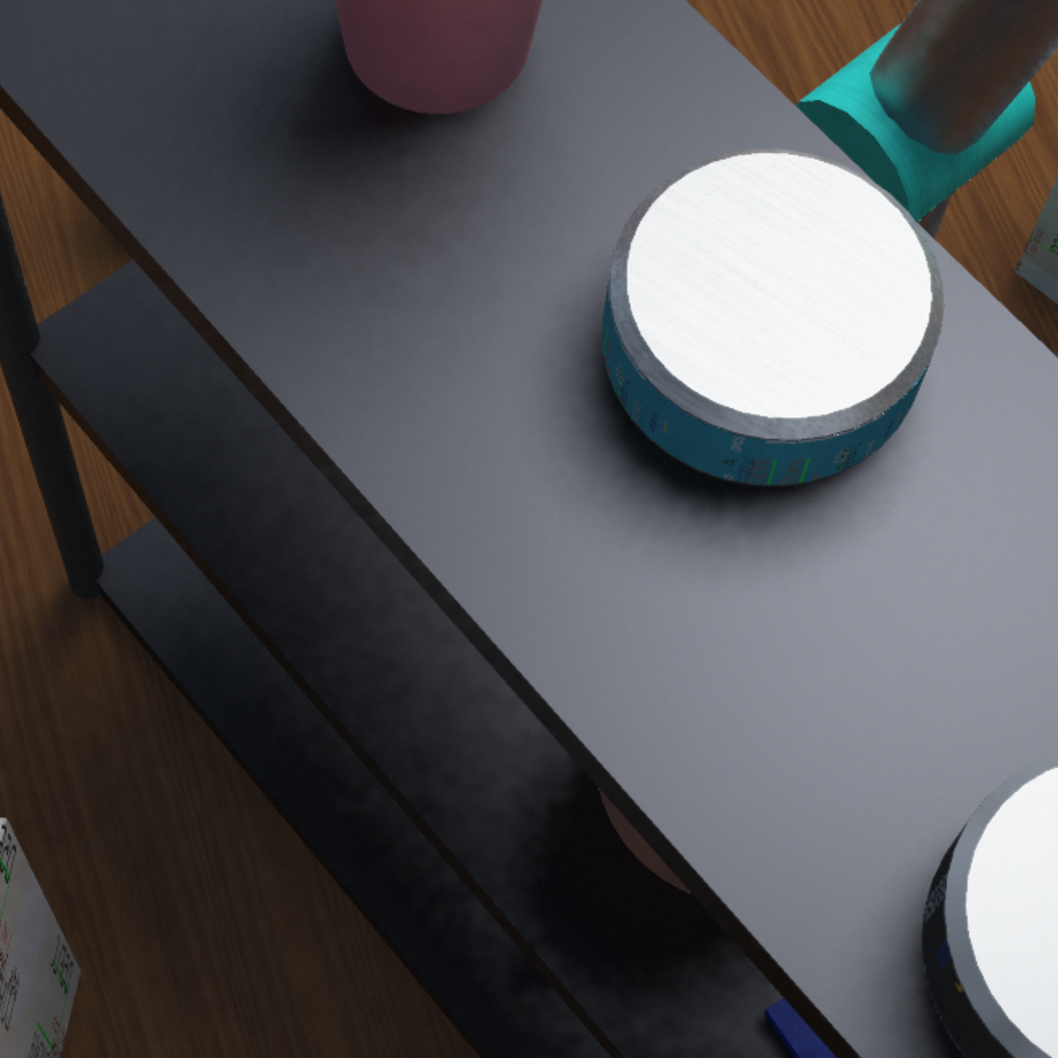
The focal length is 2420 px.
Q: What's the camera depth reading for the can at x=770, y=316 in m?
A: That's 0.608 m.
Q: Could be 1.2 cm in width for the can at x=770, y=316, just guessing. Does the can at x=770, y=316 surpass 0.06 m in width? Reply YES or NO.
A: YES
